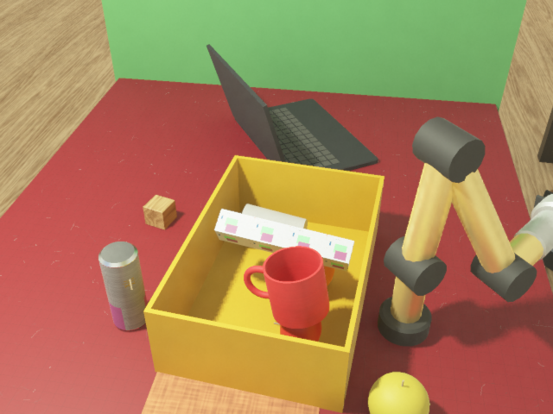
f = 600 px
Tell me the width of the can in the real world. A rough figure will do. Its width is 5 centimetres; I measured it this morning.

5 centimetres

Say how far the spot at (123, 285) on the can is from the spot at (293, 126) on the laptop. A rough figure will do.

63 centimetres

